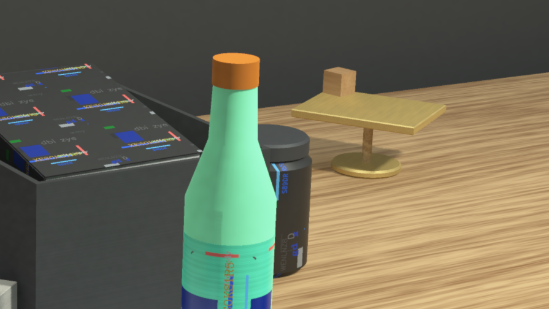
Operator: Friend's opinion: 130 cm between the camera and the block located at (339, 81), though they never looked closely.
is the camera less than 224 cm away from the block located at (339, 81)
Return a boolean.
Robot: True
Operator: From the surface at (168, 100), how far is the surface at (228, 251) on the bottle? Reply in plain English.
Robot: Straight-line distance, the surface at (228, 251) on the bottle to the surface at (168, 100): 82 cm.
